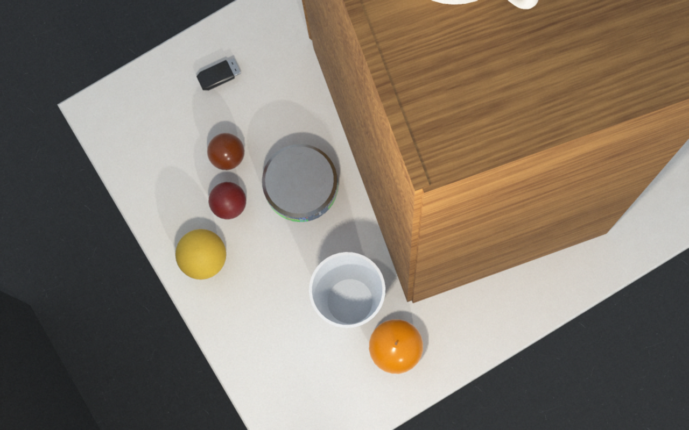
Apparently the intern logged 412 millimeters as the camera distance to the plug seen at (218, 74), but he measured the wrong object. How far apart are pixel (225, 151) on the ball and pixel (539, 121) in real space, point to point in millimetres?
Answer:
652 millimeters
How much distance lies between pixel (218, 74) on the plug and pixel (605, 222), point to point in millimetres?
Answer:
477 millimeters
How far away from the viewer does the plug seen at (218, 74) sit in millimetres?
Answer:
1610 millimeters
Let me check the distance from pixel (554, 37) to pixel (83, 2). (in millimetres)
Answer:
1674 millimeters
